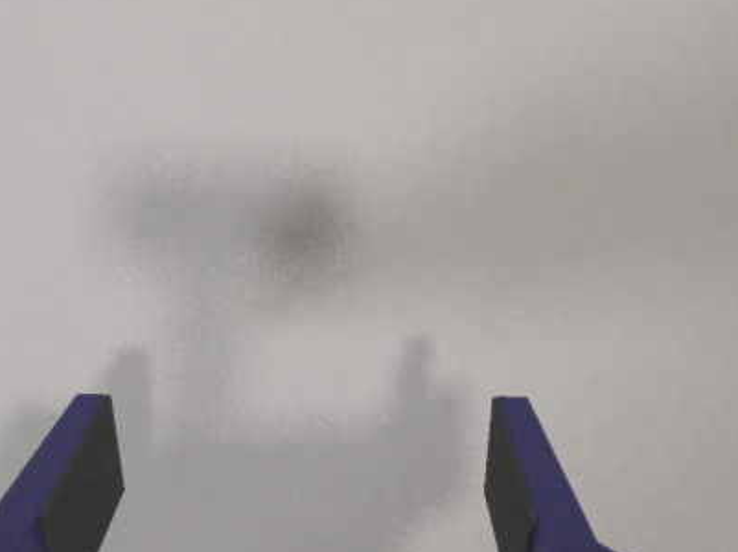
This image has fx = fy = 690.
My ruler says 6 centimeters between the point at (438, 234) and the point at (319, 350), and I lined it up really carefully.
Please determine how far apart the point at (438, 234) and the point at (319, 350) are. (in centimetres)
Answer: 6
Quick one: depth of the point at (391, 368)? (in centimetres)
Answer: 26
